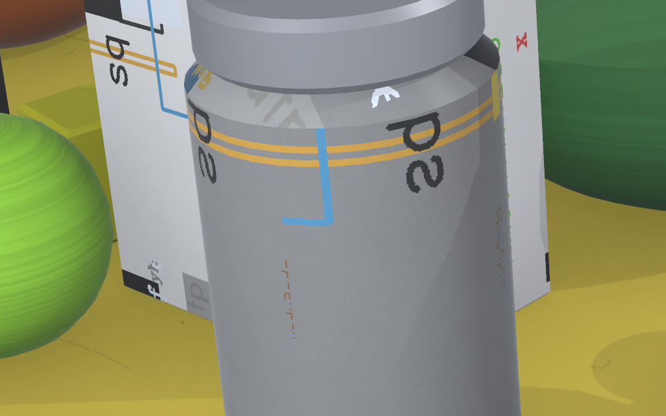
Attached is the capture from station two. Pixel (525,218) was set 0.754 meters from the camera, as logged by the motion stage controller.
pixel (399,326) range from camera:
0.591 meters.
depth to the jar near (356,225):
0.578 meters.
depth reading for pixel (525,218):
0.754 meters.
